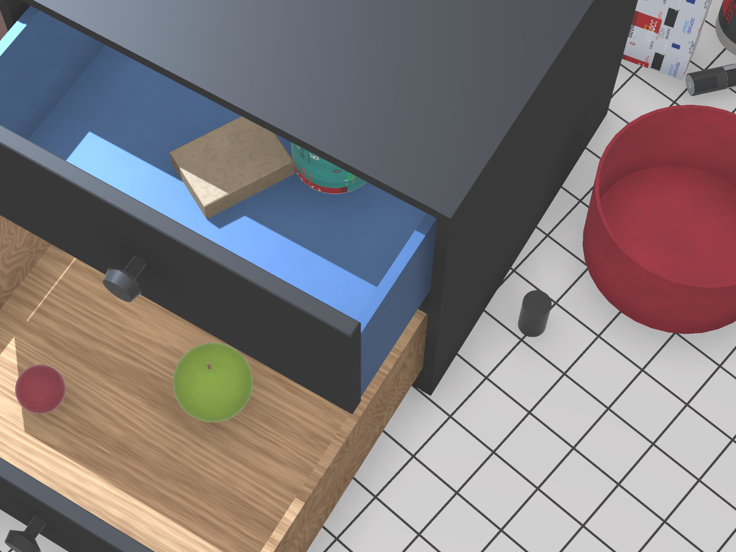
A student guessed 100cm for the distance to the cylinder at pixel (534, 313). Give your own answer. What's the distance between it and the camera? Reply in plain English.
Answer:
Looks like 122.1cm.
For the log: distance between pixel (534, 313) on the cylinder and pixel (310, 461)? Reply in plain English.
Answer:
About 21.8cm apart.
